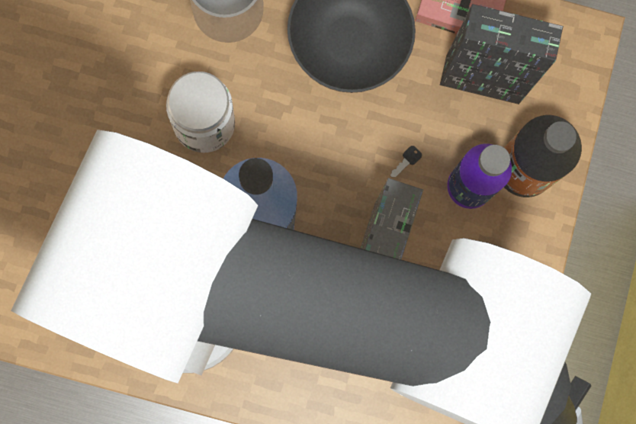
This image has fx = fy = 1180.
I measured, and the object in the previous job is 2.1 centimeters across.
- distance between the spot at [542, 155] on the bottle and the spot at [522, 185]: 8.9 centimeters.
